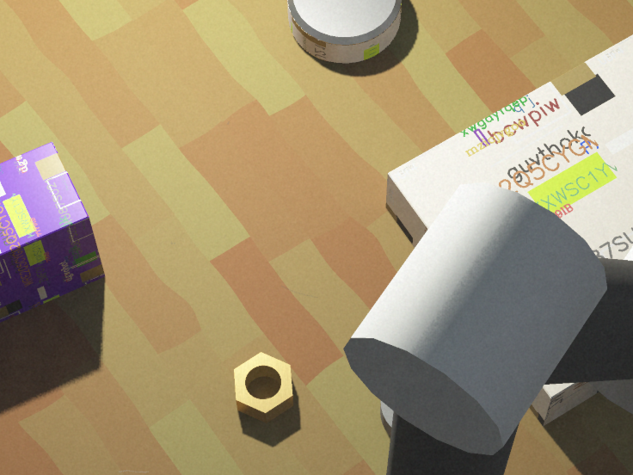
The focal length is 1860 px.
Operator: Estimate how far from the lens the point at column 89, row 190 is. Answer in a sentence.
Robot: The point at column 89, row 190 sits about 1.35 m away.
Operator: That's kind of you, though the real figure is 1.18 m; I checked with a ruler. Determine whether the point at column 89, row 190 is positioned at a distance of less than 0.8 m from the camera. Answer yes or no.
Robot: no
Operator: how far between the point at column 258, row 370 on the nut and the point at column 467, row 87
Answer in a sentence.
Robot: I get 0.24 m.
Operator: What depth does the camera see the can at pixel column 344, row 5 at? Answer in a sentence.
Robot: That's 1.2 m.
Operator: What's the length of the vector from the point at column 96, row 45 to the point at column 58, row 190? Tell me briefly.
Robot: Straight line: 0.17 m.
